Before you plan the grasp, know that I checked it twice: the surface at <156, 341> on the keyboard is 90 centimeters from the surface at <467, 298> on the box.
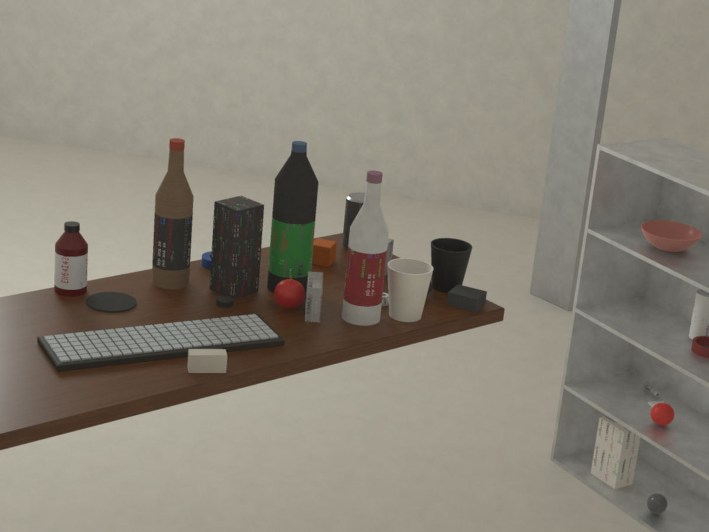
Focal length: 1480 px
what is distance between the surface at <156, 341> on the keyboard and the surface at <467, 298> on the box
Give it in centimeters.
90 centimeters
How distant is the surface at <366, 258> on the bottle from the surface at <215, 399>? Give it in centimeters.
215 centimeters
